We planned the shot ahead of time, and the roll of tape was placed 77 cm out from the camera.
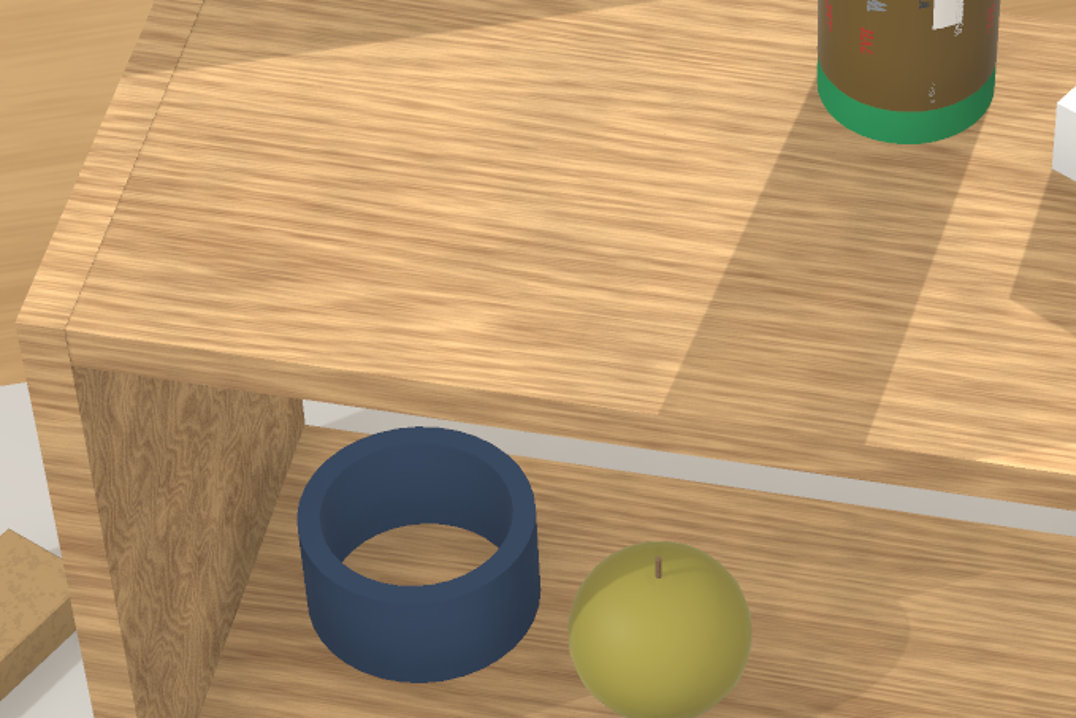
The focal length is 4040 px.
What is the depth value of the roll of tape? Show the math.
Depth = 77.0 cm, as given
Answer: 77.0 cm
